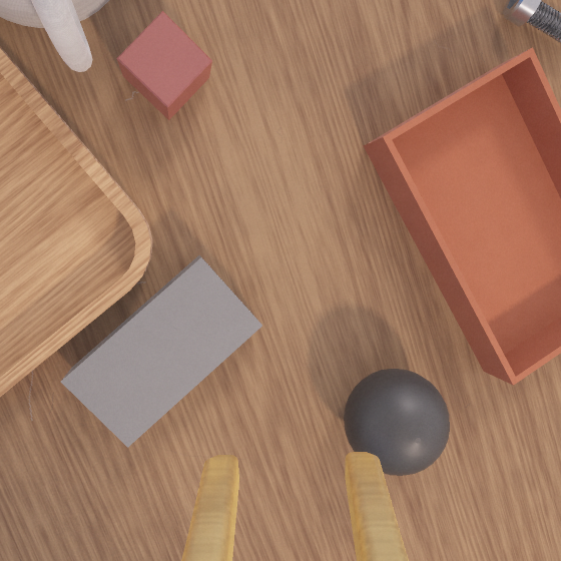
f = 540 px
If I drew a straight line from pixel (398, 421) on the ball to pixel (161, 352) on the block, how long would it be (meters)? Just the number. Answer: 0.113
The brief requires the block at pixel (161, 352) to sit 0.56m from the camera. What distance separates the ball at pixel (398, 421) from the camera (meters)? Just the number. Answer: 0.248
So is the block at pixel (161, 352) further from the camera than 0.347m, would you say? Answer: Nope
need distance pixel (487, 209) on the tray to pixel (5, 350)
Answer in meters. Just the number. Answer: 0.257
